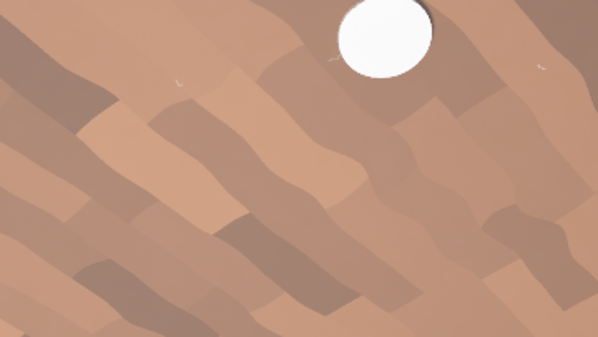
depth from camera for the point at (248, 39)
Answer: 21 centimetres
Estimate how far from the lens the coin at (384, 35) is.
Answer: 20.9 centimetres
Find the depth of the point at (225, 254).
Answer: 26 centimetres
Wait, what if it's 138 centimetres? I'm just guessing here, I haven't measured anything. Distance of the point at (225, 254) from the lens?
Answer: 26 centimetres
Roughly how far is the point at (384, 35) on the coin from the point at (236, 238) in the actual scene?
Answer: 8.5 centimetres
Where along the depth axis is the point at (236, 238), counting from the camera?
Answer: 25.5 centimetres
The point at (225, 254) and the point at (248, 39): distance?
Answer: 8.1 centimetres
